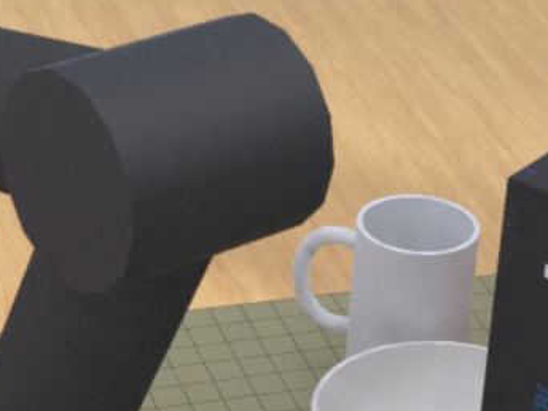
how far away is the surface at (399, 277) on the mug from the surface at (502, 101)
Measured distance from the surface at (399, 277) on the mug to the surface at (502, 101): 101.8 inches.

101.8 inches

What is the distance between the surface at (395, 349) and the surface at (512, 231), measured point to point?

15.6 inches

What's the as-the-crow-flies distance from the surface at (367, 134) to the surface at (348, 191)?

I get 8.4 inches.

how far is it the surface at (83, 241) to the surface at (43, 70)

2.9 inches

